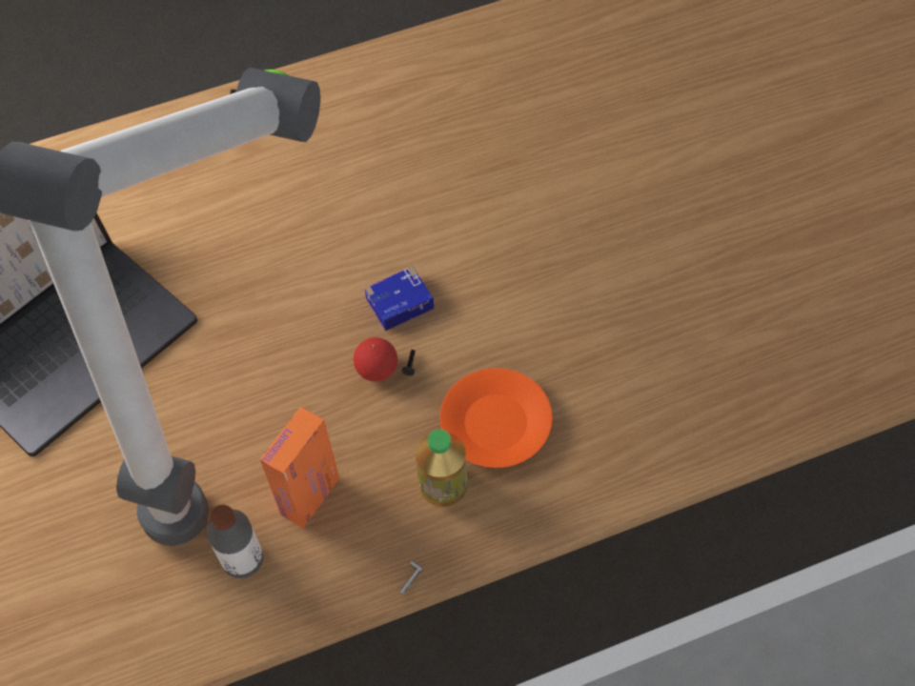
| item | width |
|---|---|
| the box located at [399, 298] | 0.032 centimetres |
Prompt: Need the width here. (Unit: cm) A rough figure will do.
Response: 0.032 centimetres can't be right. It looks like about 9 centimetres.

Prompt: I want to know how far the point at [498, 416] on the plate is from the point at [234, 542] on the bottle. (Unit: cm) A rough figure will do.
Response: Around 43 centimetres.

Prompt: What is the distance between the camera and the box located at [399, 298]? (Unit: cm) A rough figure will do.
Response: Around 189 centimetres.

